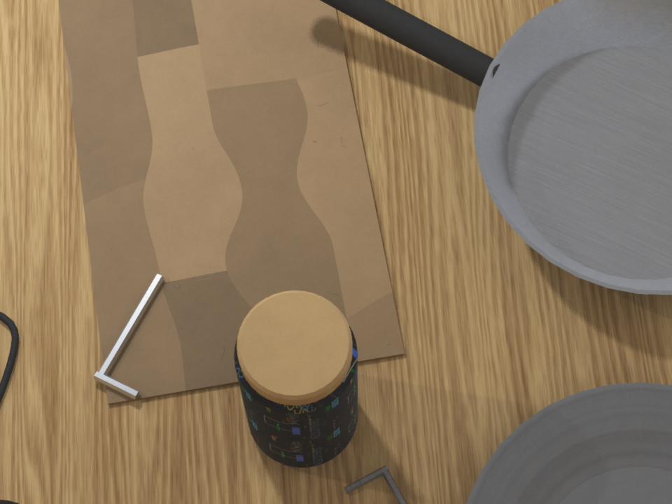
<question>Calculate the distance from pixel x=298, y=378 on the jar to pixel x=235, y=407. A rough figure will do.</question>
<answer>16 centimetres</answer>
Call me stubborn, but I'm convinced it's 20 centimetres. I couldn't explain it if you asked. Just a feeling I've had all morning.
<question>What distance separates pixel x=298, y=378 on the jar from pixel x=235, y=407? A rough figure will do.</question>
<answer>16 centimetres</answer>
